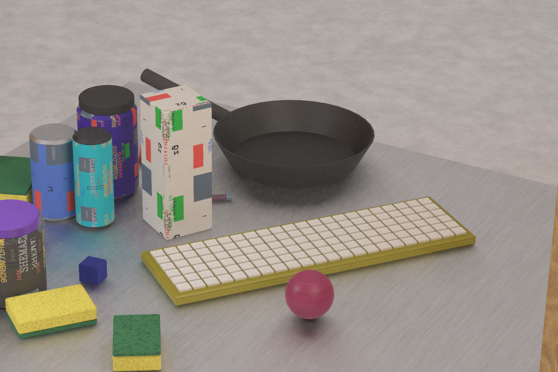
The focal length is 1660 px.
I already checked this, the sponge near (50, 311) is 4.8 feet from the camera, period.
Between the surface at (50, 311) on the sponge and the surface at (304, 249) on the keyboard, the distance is 0.9 feet.
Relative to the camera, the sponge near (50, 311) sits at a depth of 4.8 feet.
